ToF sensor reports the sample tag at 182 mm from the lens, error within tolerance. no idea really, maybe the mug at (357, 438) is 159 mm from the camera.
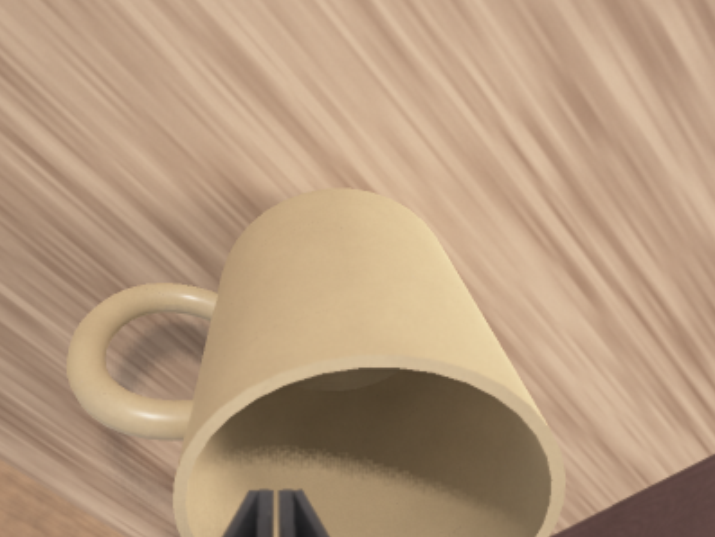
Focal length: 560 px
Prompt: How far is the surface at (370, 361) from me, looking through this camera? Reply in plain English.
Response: 108 mm, roughly.

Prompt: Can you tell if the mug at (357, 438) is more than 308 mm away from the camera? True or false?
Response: false

